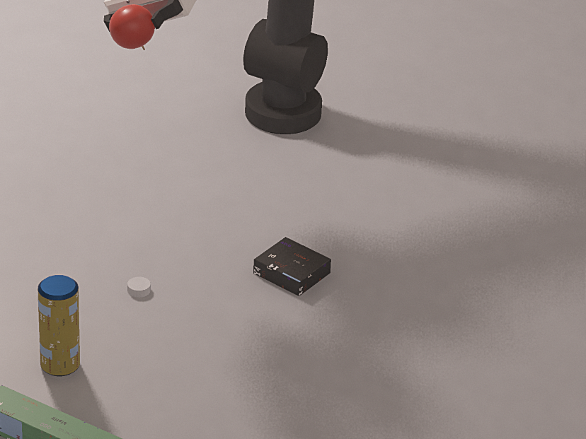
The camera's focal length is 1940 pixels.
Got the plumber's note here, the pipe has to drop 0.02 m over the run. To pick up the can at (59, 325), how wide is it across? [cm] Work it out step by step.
Depth ≈ 253.2 cm
Edges: (39, 326), (79, 324)
Size in the image = sqrt((79 - 39)^2 + (326 - 324)^2) = 40 px
Real size = depth * size in the image / focal length = 253.2 * 40 / 1940 = 5.2 cm
